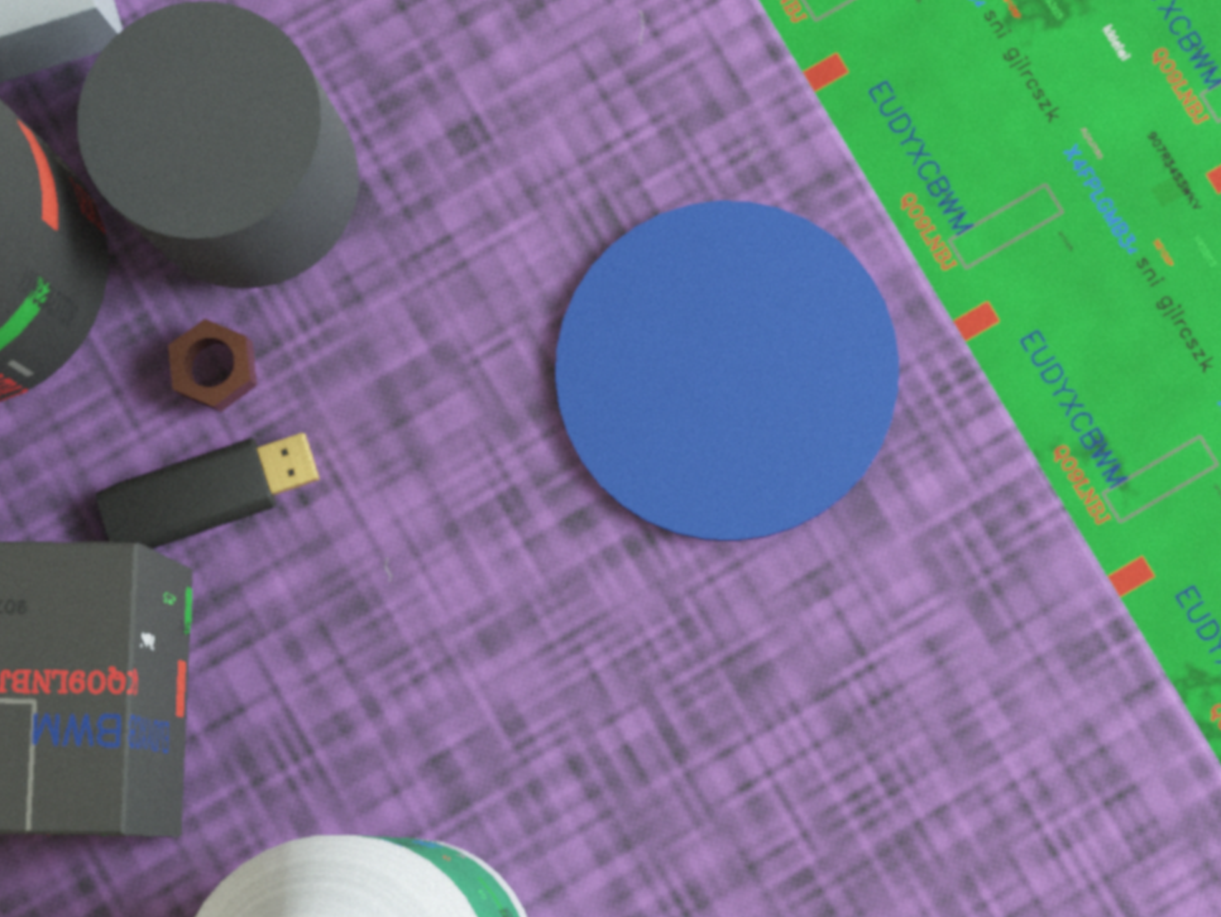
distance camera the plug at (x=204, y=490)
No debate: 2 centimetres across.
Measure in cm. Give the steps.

Actual size ≈ 2.0 cm (given)
Opposite edges: (196, 455), (220, 526)
Size in pixels = √((220 − 196)² + (526 − 455)²) = 75 px
Focal length ≈ 3000 px
Distance = focal length × actual size / size in pixels = 3000 × 2.0 / 75 = 80.0 cm
